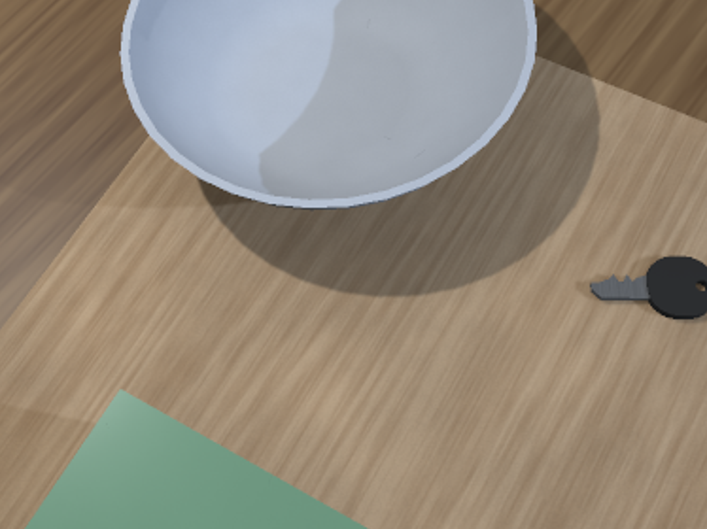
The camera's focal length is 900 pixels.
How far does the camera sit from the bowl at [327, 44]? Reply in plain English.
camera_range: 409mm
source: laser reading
409mm.
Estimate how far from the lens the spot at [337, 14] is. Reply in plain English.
Depth: 417mm.
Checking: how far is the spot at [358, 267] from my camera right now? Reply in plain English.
363mm.
